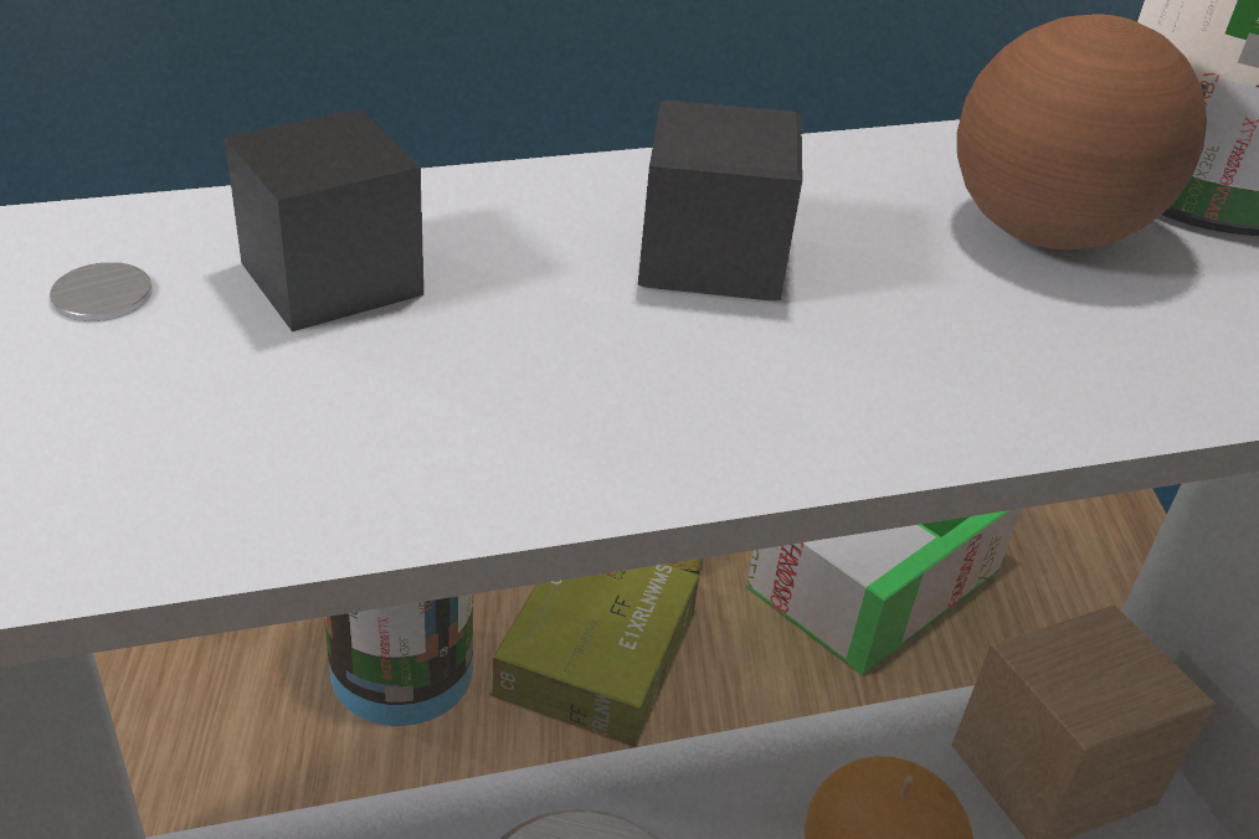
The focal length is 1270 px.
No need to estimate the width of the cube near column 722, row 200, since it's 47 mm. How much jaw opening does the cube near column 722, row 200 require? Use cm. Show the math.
Physical size = 4.7 cm (as stated)
So the width is 4.7 cm.
